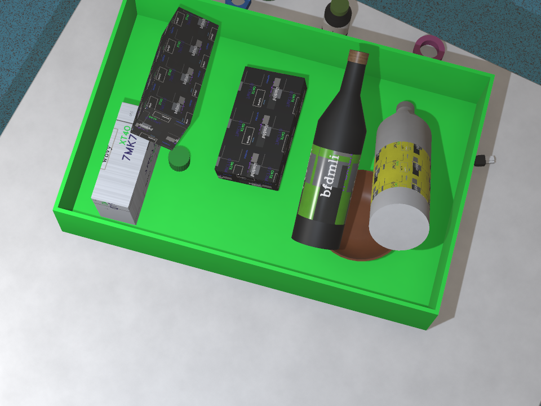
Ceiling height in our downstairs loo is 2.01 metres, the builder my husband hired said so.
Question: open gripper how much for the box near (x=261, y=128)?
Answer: 0.11 metres

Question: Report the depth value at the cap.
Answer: 2.07 metres

